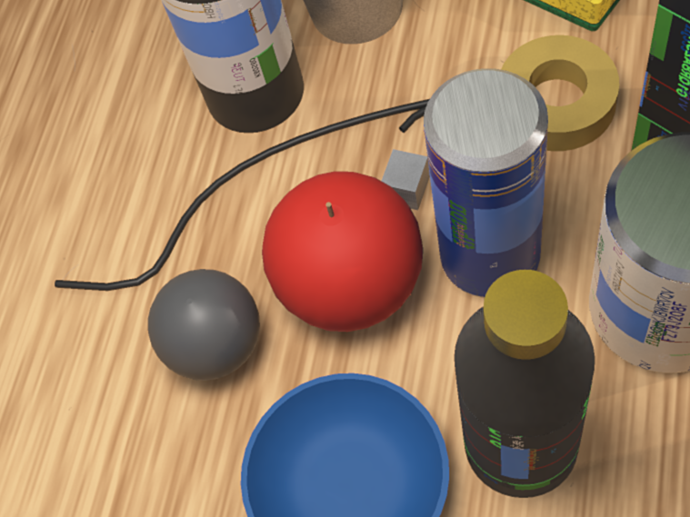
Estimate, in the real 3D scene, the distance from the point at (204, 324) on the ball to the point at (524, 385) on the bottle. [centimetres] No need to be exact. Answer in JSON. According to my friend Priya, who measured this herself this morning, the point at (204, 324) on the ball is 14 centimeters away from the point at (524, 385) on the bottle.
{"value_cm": 14}
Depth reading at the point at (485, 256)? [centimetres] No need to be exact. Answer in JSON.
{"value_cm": 40}
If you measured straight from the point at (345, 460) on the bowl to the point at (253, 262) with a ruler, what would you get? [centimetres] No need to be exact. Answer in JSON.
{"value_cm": 10}
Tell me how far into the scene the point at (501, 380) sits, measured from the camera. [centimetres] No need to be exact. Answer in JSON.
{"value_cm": 32}
